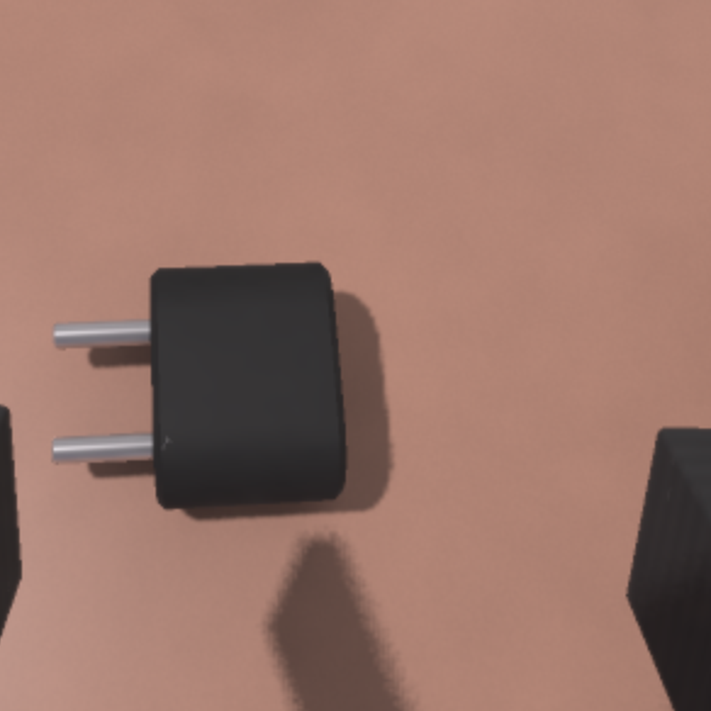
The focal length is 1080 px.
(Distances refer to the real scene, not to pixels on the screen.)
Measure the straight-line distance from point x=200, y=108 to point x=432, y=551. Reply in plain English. 92 mm or so.
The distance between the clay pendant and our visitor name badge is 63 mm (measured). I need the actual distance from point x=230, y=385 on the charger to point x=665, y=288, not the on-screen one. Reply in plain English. roughly 88 mm
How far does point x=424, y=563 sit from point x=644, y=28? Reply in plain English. Around 118 mm, point to point.
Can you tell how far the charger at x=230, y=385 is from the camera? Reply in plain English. Its depth is about 166 mm.
